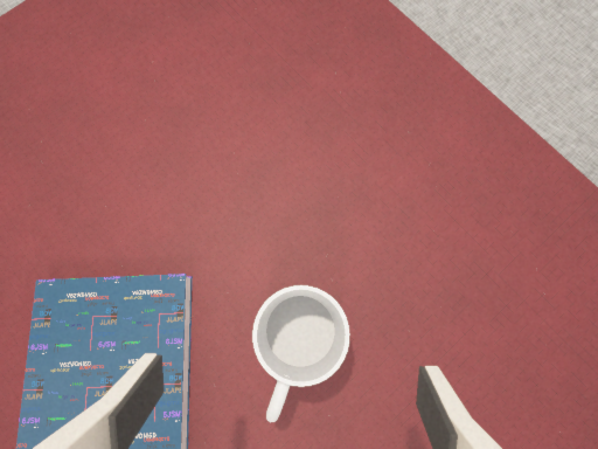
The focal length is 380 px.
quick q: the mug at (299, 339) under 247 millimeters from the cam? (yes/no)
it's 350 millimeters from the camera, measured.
No.

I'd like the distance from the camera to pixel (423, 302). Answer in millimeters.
About 362 millimeters.

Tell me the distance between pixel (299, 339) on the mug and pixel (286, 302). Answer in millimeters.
About 36 millimeters.

